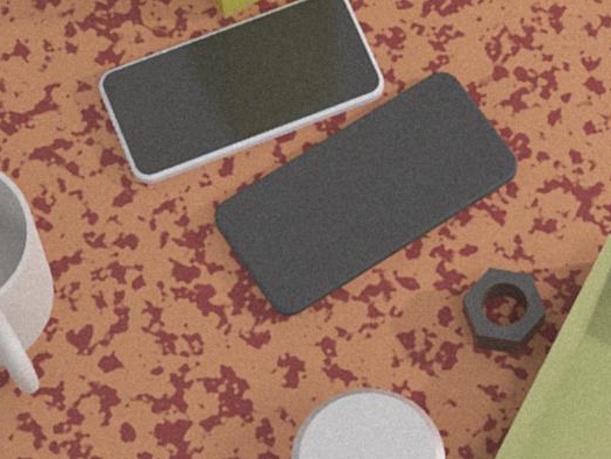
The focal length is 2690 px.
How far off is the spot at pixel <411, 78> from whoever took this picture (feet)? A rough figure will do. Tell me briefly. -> 5 feet, roughly.
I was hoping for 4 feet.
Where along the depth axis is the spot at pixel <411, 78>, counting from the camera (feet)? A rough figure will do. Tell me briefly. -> Around 5 feet.
